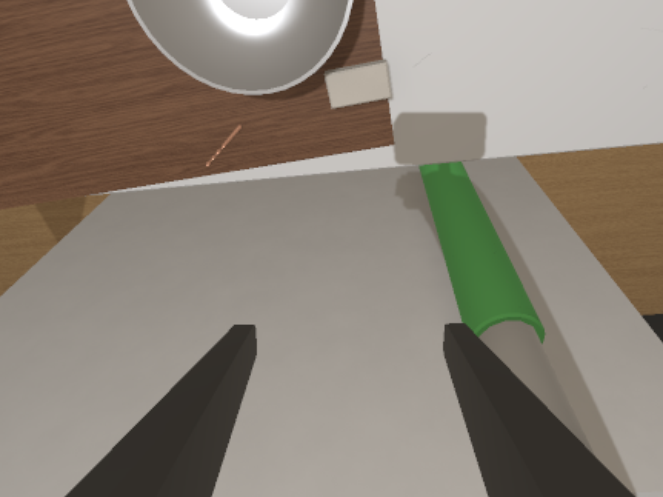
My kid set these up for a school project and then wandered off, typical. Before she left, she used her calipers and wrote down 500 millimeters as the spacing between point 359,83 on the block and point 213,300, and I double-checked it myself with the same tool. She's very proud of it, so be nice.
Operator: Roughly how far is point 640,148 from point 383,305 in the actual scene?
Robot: ~1075 millimeters.
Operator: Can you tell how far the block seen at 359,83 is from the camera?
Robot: ~328 millimeters.
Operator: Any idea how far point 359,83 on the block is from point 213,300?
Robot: 500 millimeters.
